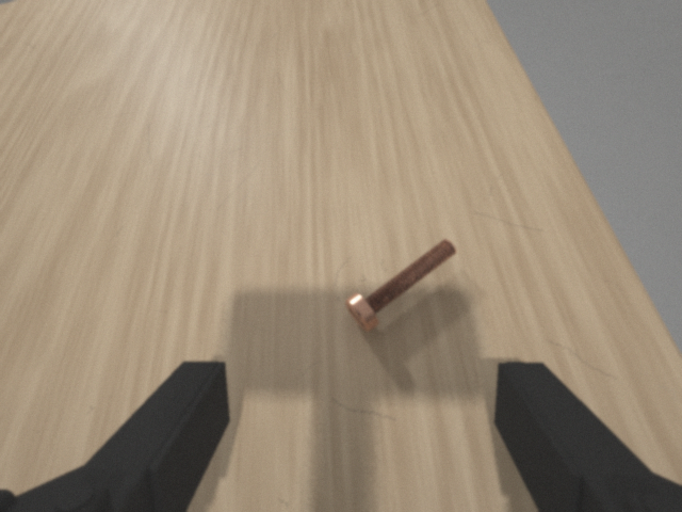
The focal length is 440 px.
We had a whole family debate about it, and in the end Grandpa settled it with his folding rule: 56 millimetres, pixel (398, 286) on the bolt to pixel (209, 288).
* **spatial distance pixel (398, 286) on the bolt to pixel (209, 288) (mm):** 56
